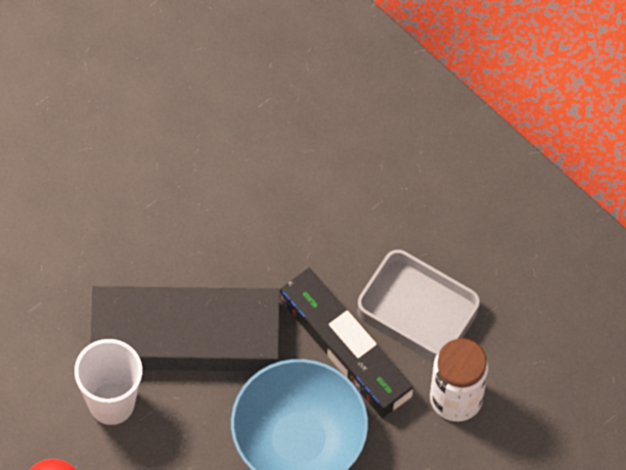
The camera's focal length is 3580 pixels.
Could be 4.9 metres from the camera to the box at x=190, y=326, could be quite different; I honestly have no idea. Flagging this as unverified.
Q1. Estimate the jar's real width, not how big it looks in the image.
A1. 0.06 metres

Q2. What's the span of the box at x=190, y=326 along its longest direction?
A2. 0.22 metres

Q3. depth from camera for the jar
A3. 4.15 metres

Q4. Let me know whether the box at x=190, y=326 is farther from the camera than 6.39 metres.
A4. no

